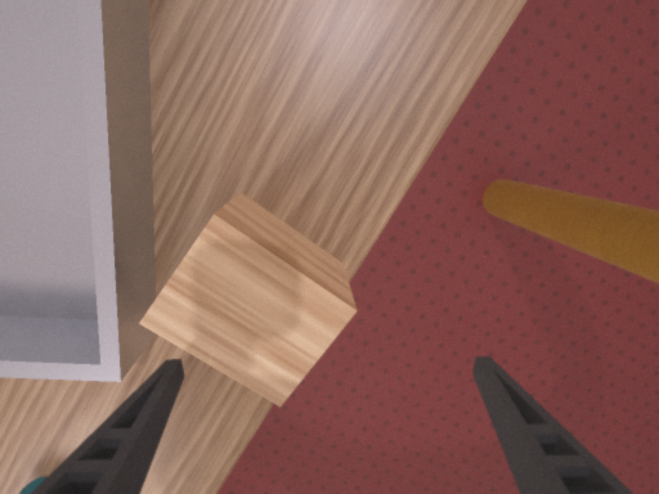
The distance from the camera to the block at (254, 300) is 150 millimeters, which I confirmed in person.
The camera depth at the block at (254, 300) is 150 millimeters.
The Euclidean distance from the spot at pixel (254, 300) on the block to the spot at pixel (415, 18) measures 142 millimeters.
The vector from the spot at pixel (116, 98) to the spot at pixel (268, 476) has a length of 1231 millimeters.
